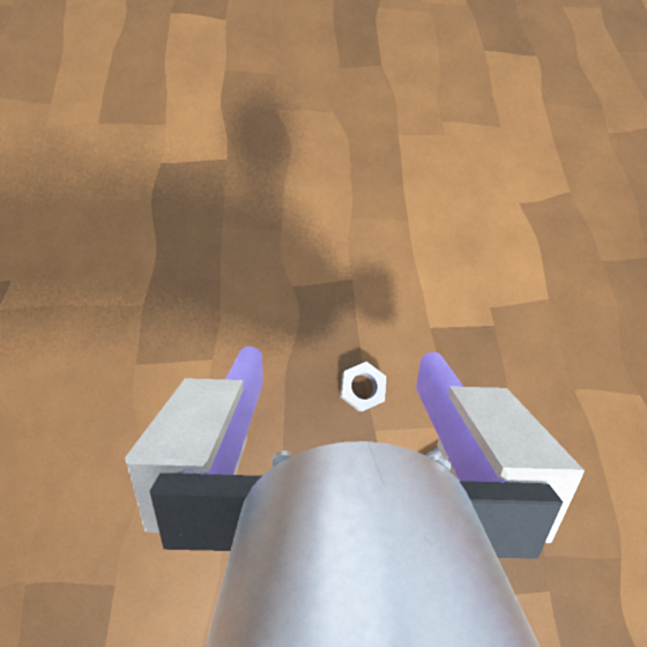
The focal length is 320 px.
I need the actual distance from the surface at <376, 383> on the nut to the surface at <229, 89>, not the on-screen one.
268 mm
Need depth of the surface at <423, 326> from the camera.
218 mm
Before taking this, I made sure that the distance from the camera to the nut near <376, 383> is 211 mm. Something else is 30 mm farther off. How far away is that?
241 mm
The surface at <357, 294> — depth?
240 mm
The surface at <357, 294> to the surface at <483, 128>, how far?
205 mm
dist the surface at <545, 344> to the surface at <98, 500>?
322 mm
